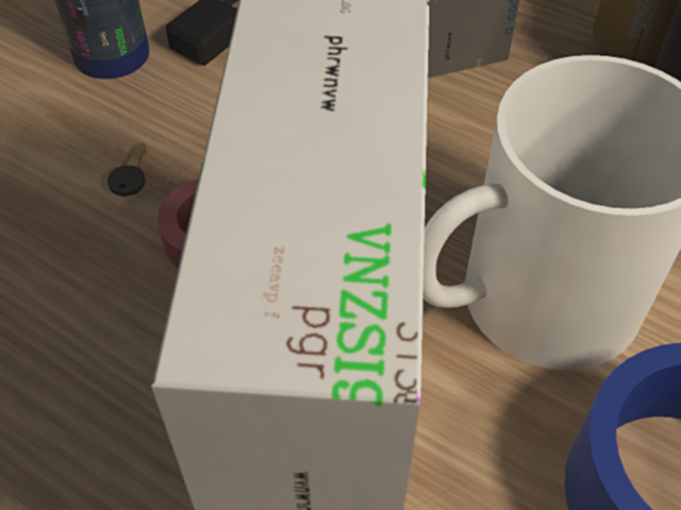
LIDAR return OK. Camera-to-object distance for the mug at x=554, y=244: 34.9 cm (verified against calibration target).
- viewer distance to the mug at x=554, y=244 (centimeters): 34.9
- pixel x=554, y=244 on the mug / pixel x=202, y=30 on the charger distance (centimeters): 28.3
